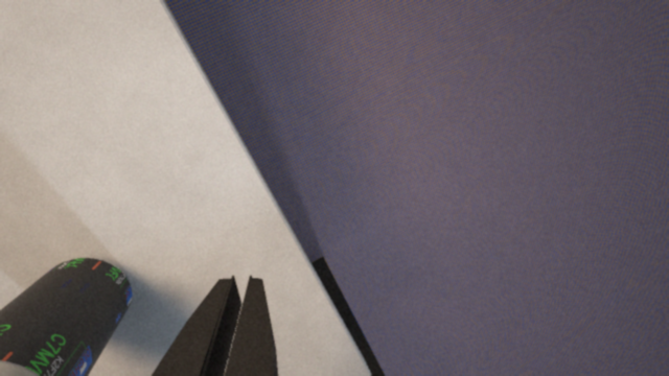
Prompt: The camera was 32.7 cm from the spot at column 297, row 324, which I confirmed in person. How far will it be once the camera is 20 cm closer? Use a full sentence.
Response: That comes to 12.7 cm.

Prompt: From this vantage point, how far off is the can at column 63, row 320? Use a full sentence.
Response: The can at column 63, row 320 is at a depth of 19.5 cm.

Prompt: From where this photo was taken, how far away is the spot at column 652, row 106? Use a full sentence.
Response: The distance from the camera to the spot at column 652, row 106 is 146.4 cm.

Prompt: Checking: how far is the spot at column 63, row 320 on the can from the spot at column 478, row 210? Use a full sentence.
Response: Between the spot at column 63, row 320 on the can and the spot at column 478, row 210, the distance is 138.4 cm.

